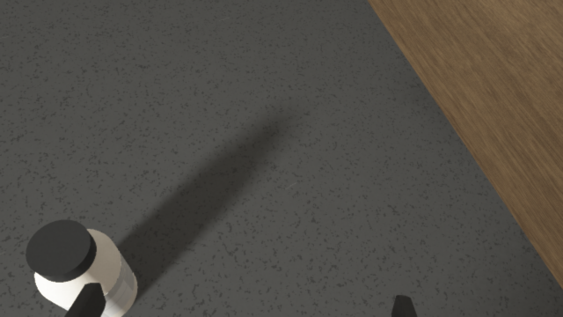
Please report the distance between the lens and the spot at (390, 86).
446 mm
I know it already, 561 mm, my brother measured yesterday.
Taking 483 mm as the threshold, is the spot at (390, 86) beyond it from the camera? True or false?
true
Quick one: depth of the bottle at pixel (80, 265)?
240 mm
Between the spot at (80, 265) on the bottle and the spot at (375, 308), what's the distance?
282 mm
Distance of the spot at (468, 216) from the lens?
462 mm
